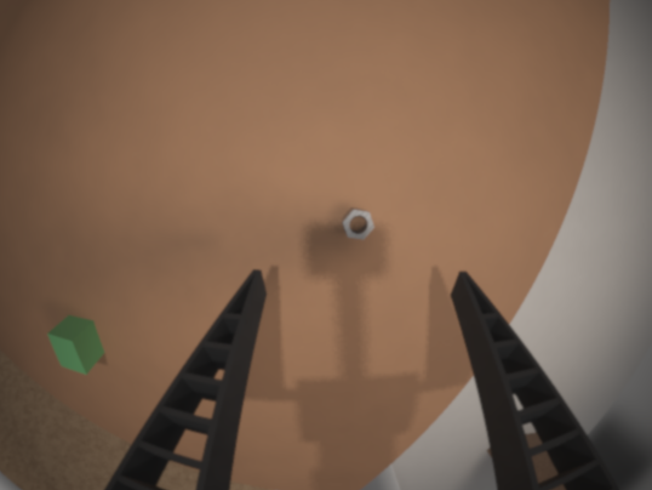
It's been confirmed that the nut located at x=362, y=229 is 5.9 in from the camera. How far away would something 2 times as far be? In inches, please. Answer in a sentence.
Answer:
That would be 11.8 in.
